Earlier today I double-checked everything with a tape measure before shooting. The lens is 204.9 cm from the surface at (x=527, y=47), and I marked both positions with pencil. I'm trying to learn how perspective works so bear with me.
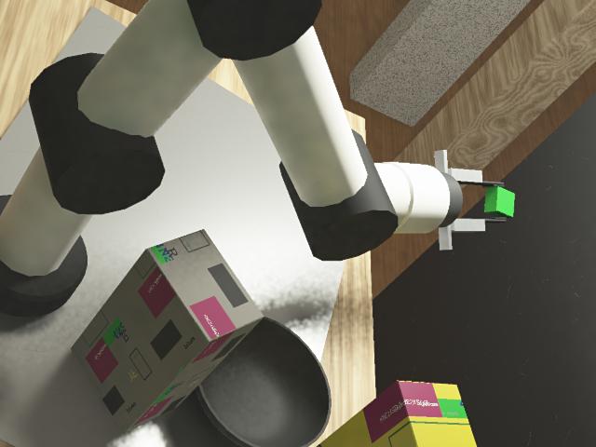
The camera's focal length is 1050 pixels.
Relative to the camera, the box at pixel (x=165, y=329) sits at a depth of 69.7 cm.
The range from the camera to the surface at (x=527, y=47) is 204.9 cm.
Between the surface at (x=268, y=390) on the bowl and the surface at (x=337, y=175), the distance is 20 cm.
